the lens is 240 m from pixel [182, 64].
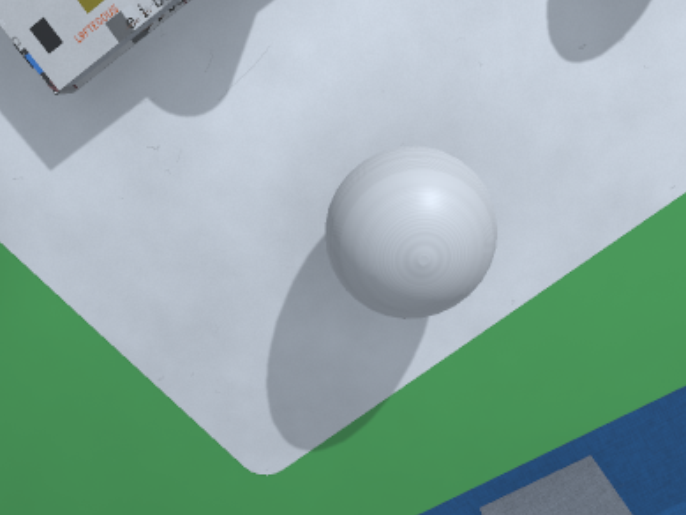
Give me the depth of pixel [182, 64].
It looks closer to 241mm, so I'd double-check that 240 m.

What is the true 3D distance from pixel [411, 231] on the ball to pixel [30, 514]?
They're about 270mm apart.

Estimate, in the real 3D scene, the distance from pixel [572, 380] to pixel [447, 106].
Roughly 151mm.

